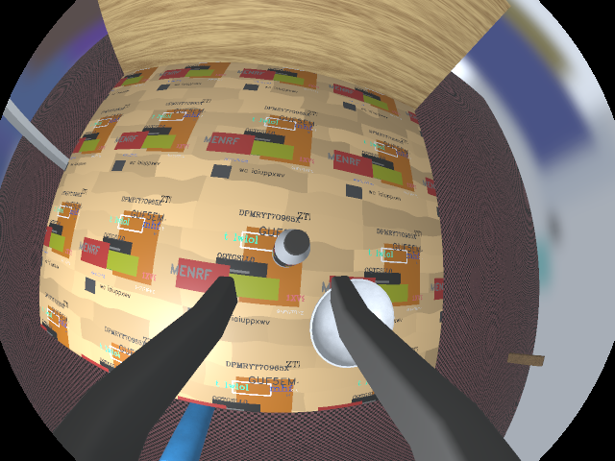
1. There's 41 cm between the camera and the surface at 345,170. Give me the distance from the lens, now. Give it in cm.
The surface at 345,170 is at a depth of 41 cm.
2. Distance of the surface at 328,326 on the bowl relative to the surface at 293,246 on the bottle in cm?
The Euclidean distance from the surface at 293,246 on the bottle to the surface at 328,326 on the bowl measures 17.8 cm.
